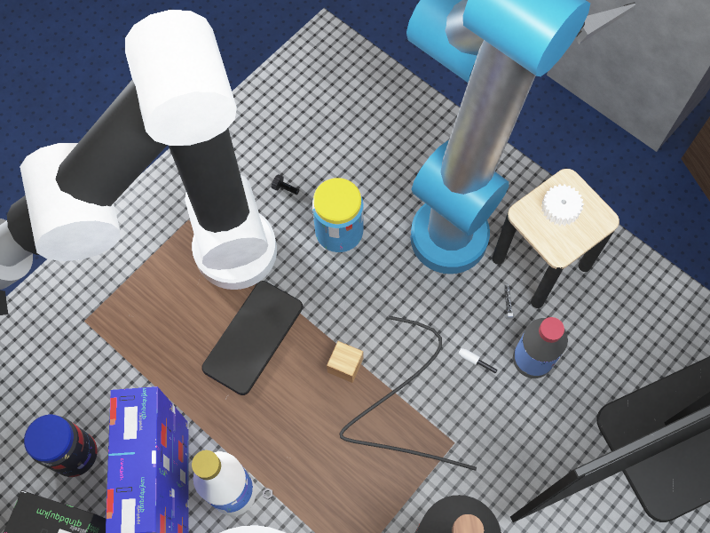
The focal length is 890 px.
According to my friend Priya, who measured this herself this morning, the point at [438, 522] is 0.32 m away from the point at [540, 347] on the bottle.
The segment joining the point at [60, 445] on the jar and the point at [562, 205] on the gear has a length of 0.71 m.
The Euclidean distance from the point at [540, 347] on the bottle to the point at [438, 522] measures 0.32 m.
